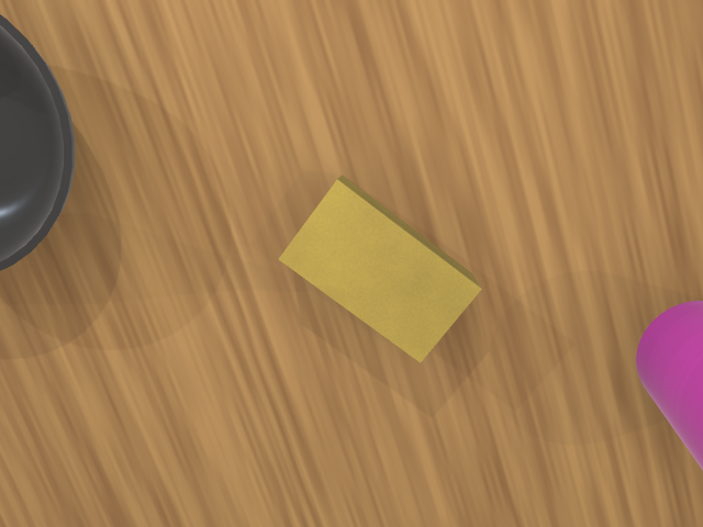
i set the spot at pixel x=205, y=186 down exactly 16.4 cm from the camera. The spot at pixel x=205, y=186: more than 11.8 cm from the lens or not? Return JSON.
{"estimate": true}

